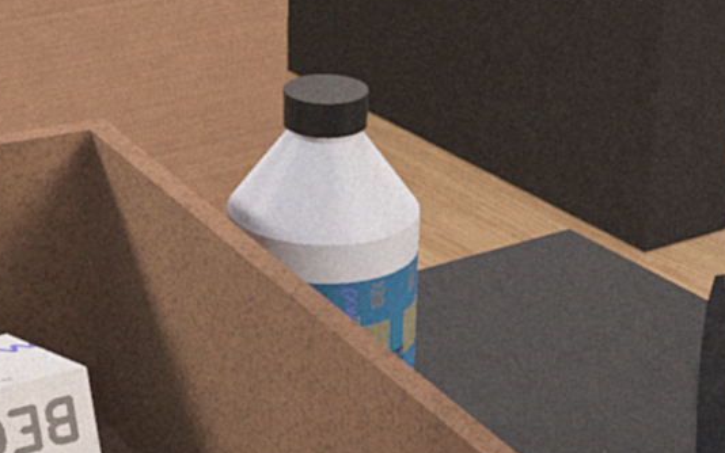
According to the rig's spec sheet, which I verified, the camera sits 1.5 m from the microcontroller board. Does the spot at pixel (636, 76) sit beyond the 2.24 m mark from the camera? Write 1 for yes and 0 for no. 1
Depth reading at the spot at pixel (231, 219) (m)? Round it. Relative to the camera, the spot at pixel (231, 219) sits at a depth of 0.85 m.
